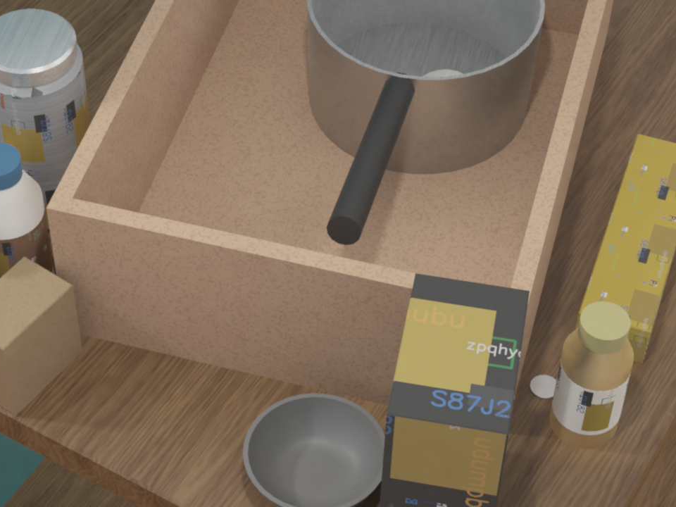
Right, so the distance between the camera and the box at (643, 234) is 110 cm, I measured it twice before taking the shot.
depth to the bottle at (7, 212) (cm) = 102.8
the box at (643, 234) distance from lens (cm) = 110
